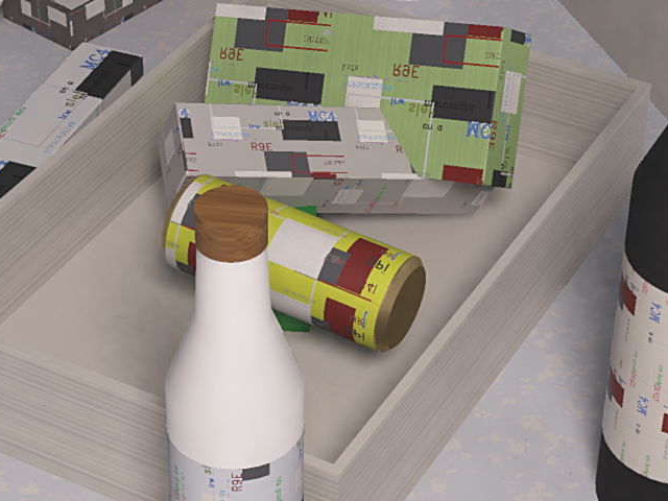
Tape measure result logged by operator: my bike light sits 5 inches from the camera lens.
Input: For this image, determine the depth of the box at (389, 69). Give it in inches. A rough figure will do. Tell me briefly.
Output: Approximately 46 inches.
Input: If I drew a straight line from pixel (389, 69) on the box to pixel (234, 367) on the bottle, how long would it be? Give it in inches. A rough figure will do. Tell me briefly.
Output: roughly 14 inches
